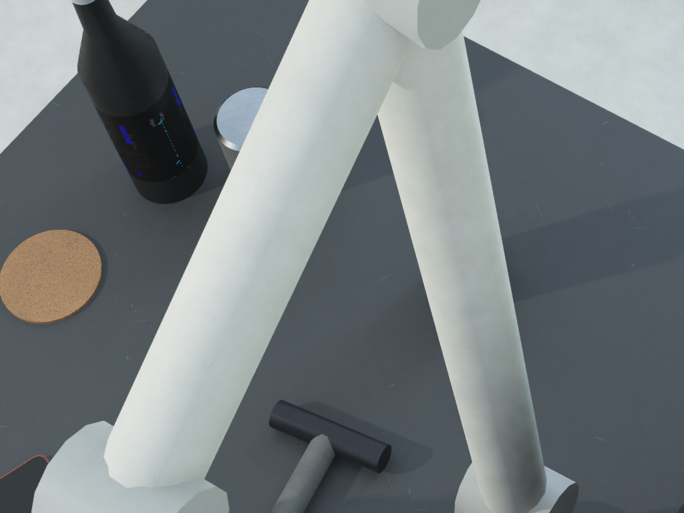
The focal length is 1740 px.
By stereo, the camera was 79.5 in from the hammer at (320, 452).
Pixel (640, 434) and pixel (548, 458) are 4.3 in apart.
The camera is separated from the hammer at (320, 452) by 79.5 in.
